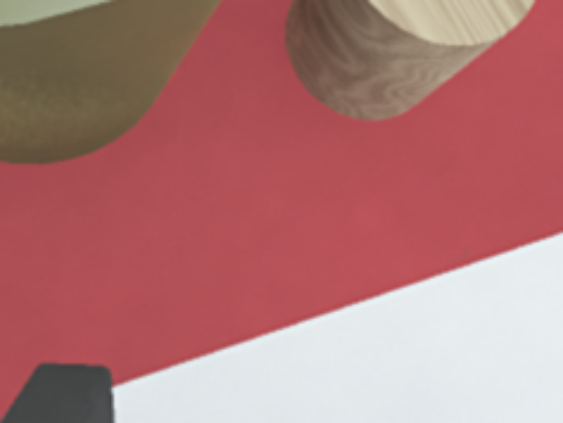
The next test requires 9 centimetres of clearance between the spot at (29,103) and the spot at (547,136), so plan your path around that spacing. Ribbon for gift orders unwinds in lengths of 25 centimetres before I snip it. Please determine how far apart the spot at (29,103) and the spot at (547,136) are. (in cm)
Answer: Roughly 12 centimetres.
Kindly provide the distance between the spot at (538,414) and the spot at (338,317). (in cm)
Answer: Roughly 5 centimetres.
